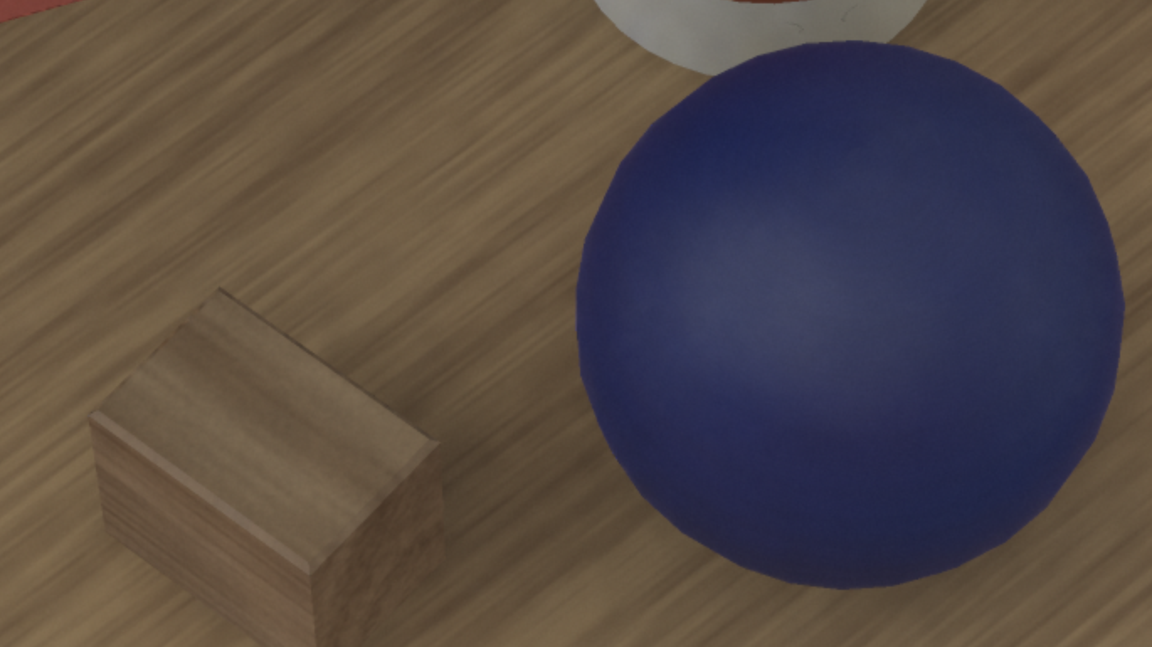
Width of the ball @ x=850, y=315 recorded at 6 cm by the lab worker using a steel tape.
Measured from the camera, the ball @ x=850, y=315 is 55 cm away.
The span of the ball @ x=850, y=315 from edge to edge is 6 cm.
